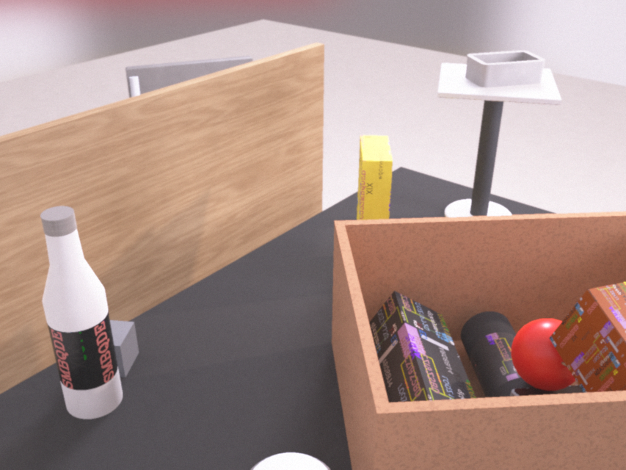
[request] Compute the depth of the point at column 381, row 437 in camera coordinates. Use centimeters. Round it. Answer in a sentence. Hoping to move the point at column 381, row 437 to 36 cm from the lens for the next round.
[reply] The z-distance from the camera to the point at column 381, row 437 is 51 cm.
